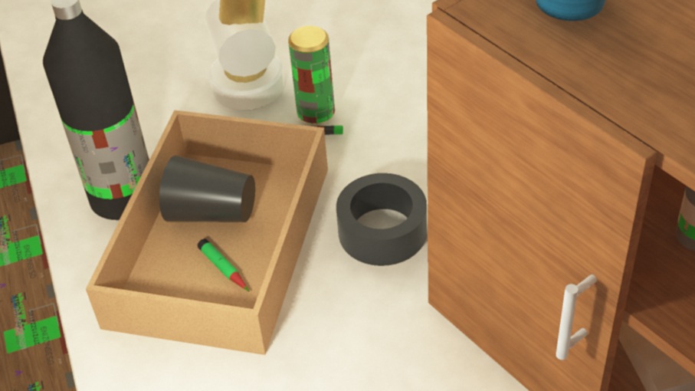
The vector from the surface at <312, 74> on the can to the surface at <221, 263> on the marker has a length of 285mm.
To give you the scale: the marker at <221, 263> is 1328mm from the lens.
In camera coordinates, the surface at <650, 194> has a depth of 1094mm.
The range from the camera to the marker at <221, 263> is 1328mm.
